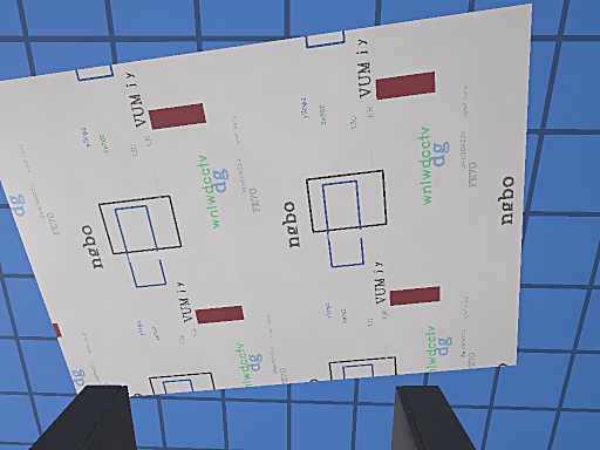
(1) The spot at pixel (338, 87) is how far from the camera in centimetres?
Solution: 20.7 centimetres
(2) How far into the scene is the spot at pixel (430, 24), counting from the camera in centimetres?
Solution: 19.6 centimetres
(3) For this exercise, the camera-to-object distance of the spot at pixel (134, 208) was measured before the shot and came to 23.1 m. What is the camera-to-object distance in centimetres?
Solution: Roughly 23.1 centimetres. The 23.1 m figure must have the wrong number or unit.
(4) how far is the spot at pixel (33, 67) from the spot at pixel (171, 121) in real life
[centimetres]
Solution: 7.7 centimetres
